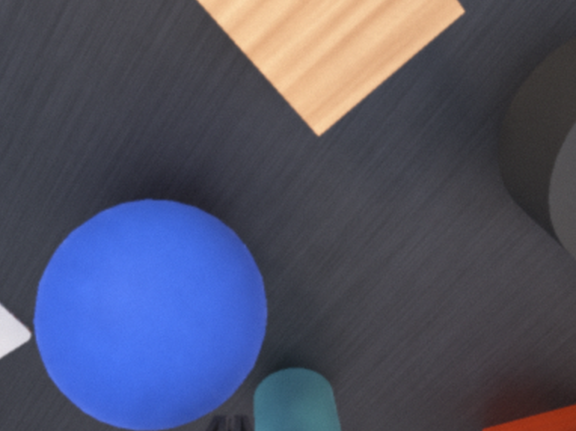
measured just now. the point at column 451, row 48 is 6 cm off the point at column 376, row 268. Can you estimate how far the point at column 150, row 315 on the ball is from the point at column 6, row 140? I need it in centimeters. 6.3 cm
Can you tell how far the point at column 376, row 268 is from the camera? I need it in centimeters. 15.4 cm
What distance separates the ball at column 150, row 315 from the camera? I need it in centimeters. 9.9 cm
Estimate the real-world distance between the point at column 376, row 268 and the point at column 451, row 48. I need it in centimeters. 6 cm
